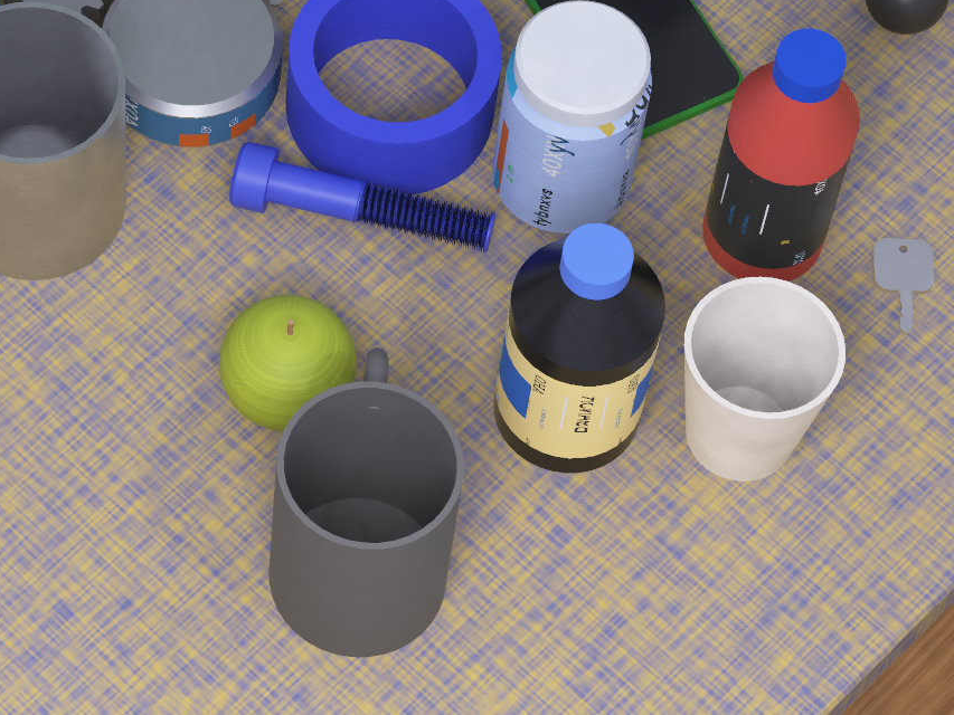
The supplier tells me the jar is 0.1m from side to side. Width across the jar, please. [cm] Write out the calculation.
Real span = 10.0 cm (your figure)
There's nothing to calculate: the width is 10.0 cm.
